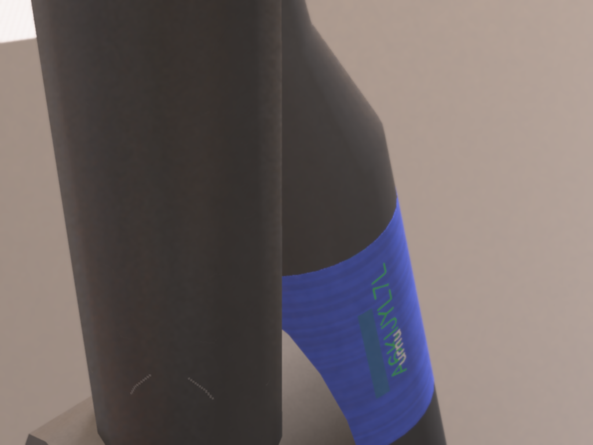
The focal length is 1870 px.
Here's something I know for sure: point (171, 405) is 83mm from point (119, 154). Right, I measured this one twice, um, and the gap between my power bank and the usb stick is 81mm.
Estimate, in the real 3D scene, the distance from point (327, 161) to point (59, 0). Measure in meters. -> 0.221 m
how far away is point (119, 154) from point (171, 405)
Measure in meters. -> 0.083 m
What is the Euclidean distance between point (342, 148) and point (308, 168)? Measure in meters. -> 0.012 m
